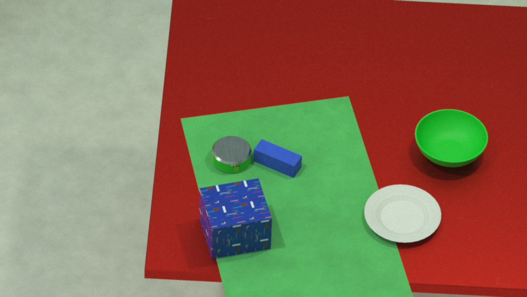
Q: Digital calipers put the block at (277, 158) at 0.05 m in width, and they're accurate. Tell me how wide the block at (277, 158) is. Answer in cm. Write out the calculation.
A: Real size = 5.0 cm (your figure)
No estimate is needed, so the answer is 5.0 cm.
